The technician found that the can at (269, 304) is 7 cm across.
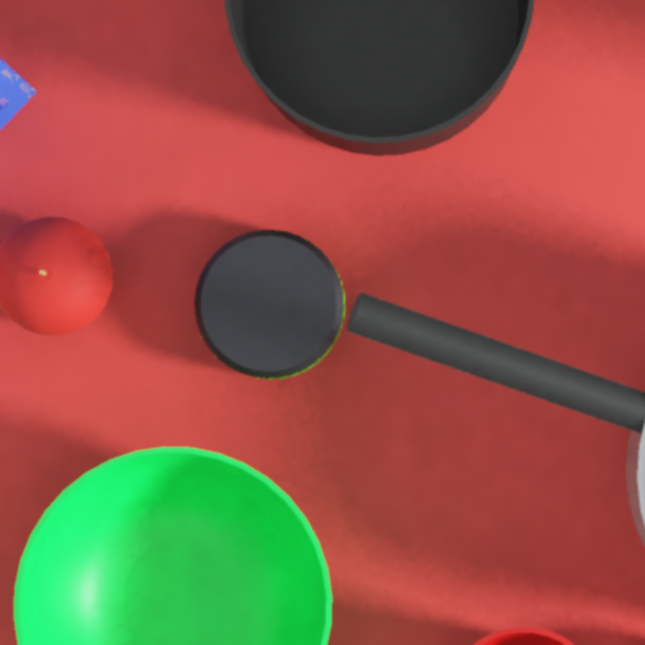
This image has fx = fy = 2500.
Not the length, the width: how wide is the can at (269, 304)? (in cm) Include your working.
Physical size = 7.0 cm (from the question)
So the width is 7.0 cm.
